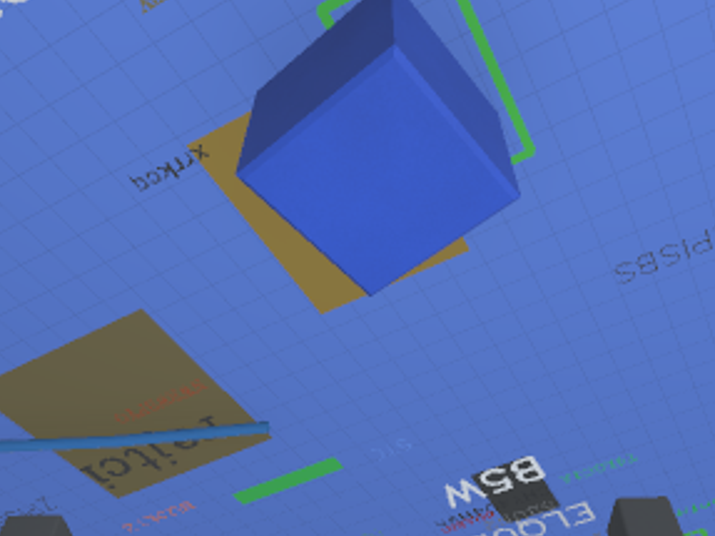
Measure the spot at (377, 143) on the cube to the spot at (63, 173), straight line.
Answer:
10 cm
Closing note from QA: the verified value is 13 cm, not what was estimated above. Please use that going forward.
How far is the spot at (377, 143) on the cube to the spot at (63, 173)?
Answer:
13 cm
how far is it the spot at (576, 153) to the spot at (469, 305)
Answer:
8 cm
